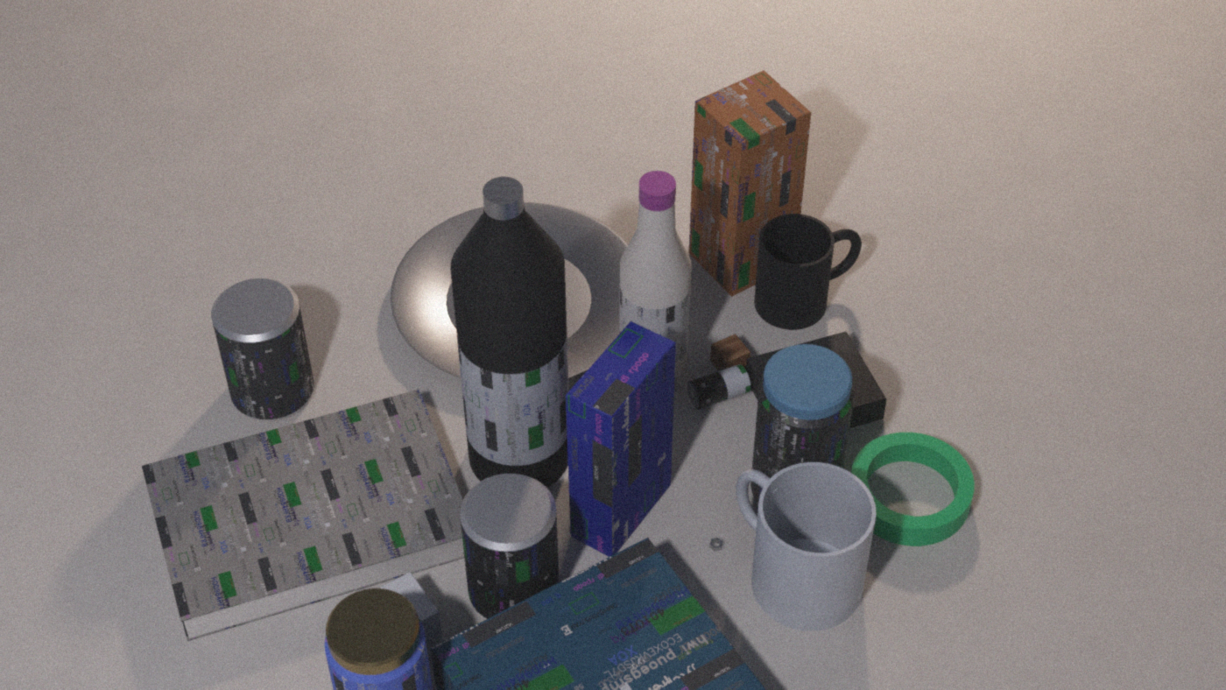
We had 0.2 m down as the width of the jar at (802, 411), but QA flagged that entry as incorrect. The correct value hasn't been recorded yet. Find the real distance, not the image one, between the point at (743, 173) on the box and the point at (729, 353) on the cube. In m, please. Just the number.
0.16

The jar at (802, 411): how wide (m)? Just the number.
0.07

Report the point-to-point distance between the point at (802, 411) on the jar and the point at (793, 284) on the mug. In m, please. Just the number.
0.23

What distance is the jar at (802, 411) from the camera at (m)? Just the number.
1.42

